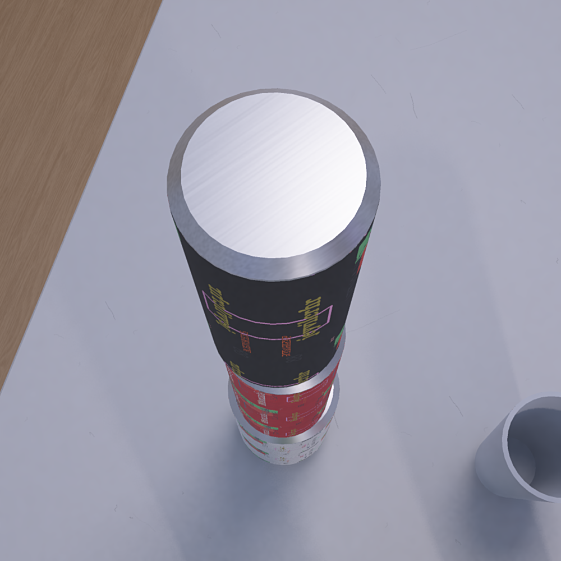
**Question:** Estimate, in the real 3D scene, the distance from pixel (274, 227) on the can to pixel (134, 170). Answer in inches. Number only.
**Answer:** 18.3

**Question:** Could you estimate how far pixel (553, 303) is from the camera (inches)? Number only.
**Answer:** 22.8

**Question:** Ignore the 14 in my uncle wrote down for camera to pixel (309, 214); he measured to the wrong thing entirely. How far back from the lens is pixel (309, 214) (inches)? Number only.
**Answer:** 6.9

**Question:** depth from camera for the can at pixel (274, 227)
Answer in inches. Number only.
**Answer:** 6.9

